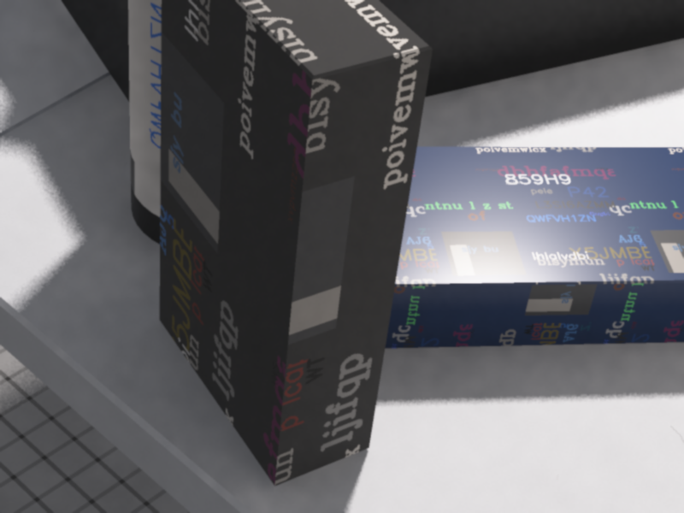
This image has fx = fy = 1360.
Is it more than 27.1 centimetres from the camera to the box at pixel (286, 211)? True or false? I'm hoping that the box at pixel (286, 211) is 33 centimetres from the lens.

True.

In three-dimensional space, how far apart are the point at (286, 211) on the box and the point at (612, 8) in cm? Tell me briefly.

Roughly 34.6 centimetres.

